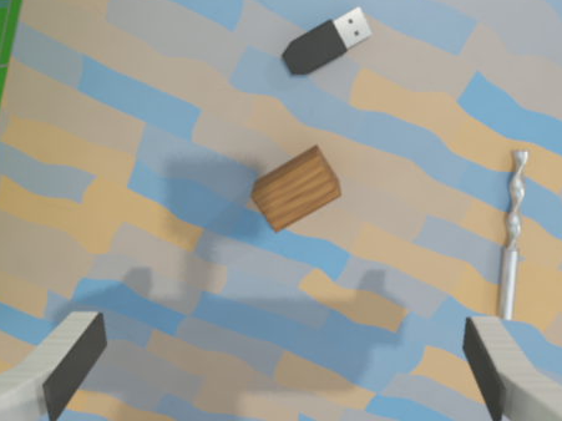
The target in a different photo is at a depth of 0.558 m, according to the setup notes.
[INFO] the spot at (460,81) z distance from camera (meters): 0.225
